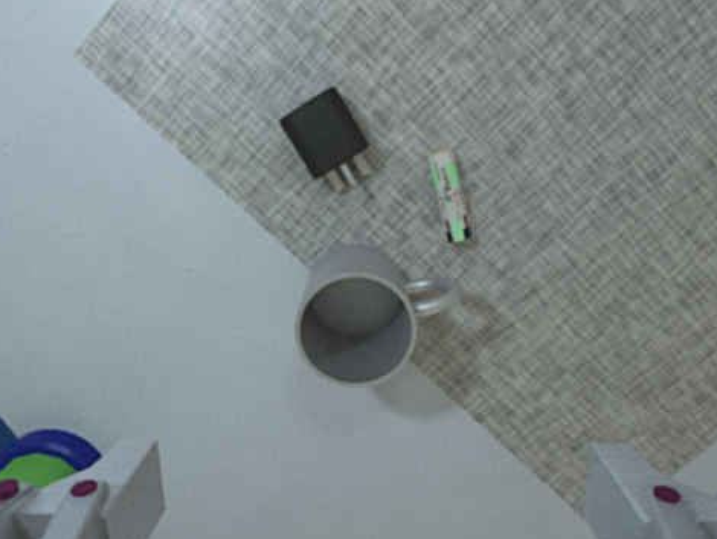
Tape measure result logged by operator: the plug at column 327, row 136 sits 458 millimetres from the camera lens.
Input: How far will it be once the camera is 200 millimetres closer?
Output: 258 millimetres
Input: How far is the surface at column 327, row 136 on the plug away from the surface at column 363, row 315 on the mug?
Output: 178 millimetres
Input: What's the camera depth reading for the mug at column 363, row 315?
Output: 534 millimetres
